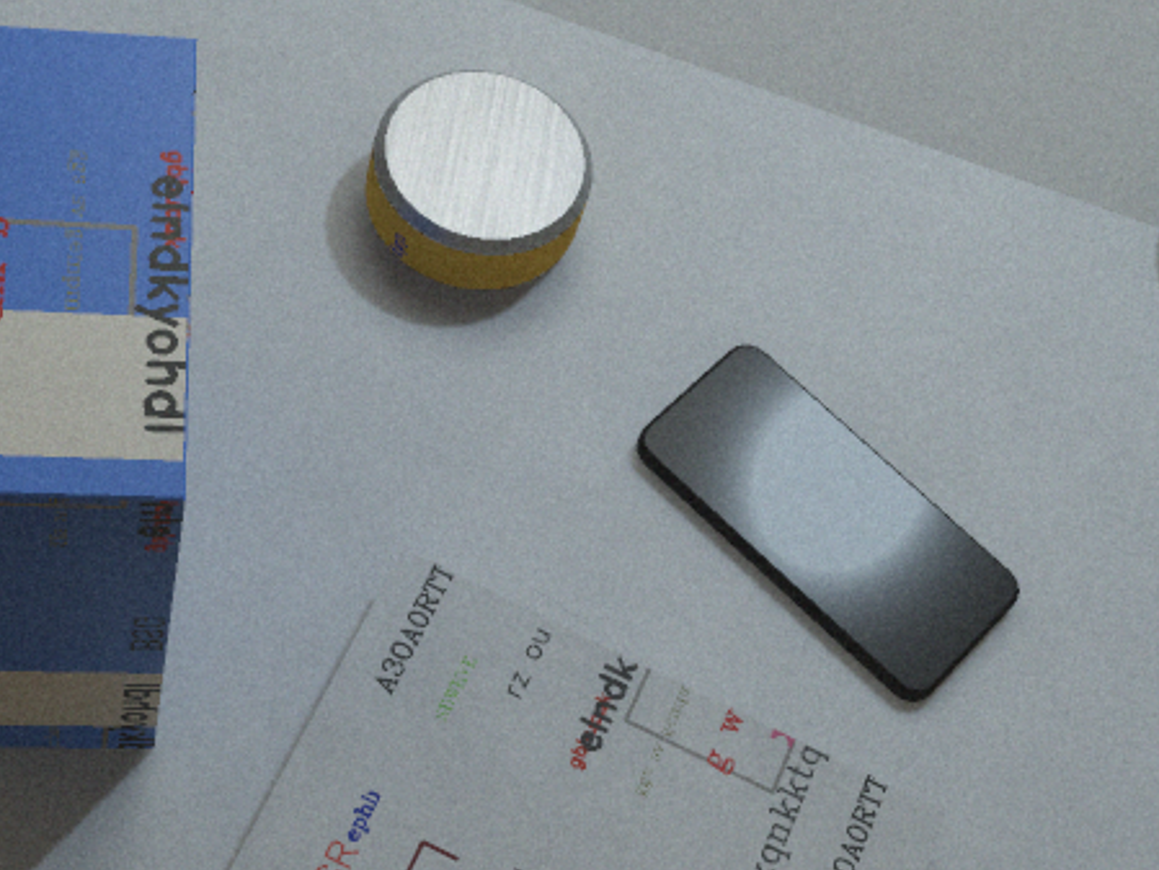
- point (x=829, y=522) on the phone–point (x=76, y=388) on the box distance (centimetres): 33.5
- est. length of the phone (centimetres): 14.2
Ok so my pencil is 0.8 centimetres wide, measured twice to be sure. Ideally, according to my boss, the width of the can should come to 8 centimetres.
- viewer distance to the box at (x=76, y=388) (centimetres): 68.4
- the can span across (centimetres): 8.4
